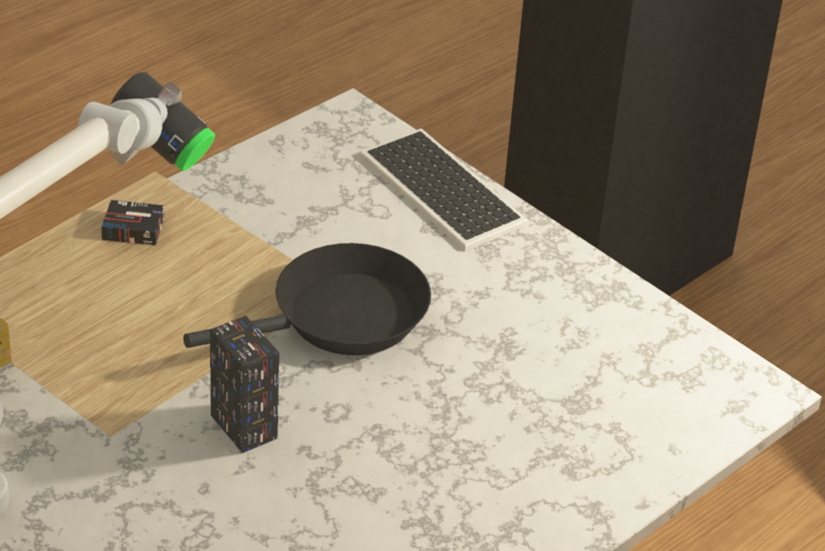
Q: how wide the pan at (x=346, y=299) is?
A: Approximately 0.8 feet
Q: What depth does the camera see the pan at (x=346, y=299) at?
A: Approximately 10.4 feet
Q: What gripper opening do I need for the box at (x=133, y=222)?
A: Approximately 0.3 feet
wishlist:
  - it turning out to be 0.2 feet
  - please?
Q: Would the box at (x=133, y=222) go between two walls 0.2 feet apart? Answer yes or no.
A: No
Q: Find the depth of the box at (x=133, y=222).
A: Approximately 10.7 feet
